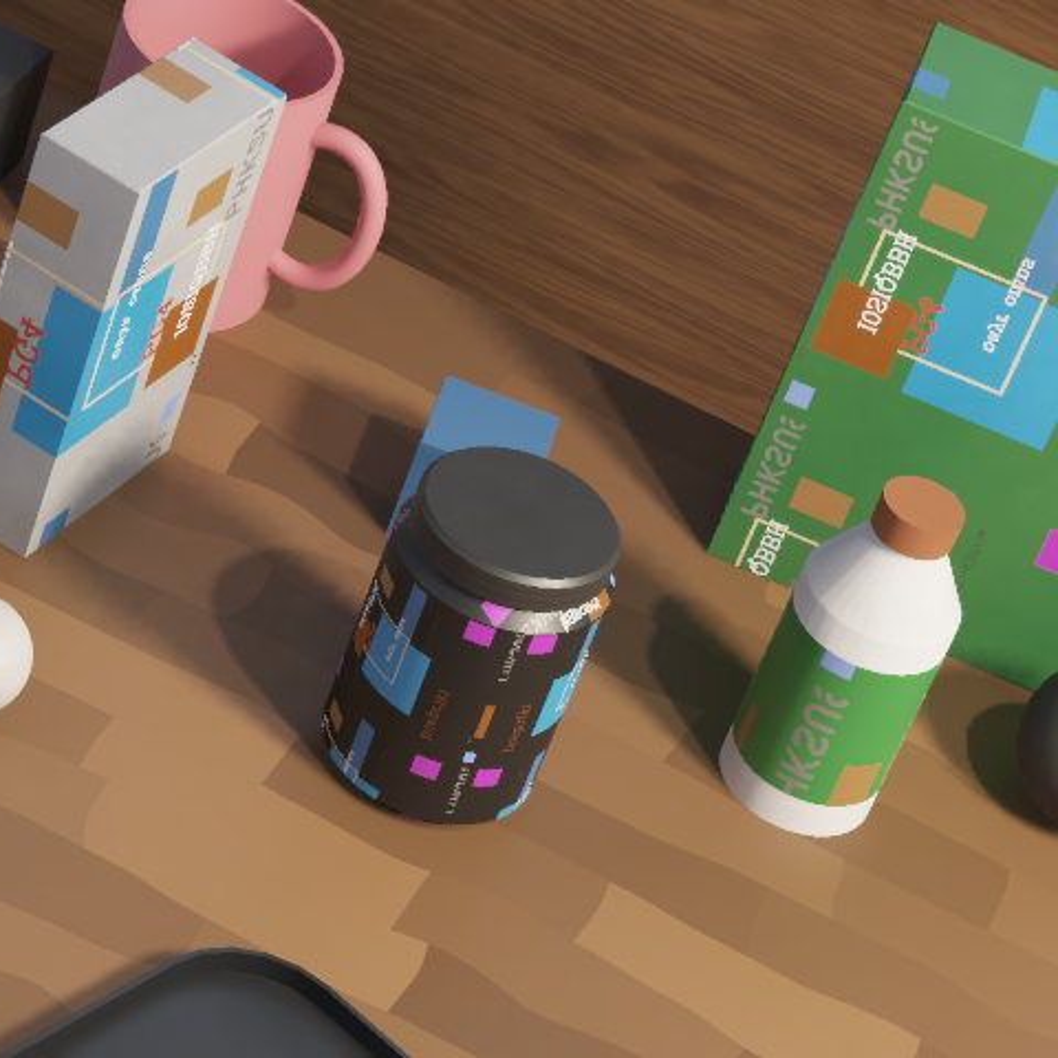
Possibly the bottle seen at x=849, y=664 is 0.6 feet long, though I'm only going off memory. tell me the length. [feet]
I'd put the bottle seen at x=849, y=664 at 0.5 feet.
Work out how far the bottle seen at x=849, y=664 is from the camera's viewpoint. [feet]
5.3 feet.
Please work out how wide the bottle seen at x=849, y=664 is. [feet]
Roughly 0.2 feet.
